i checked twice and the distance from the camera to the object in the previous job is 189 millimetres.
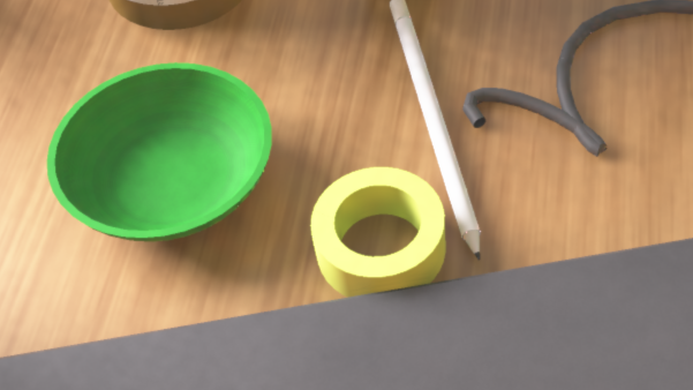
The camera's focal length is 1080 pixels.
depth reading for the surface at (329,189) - 407 millimetres.
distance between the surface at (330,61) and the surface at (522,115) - 88 millimetres.
